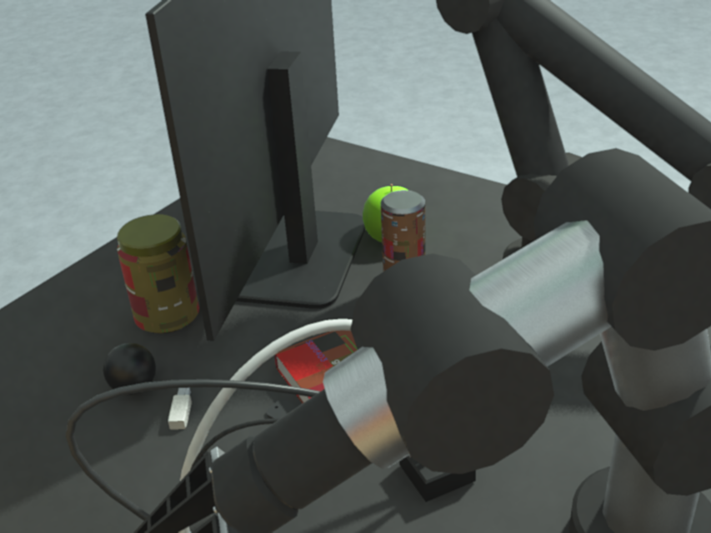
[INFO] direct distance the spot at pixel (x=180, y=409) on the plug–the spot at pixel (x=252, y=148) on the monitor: 29.8 centimetres
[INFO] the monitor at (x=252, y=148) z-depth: 97.7 centimetres
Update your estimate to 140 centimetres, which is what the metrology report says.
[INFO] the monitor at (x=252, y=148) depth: 140 centimetres
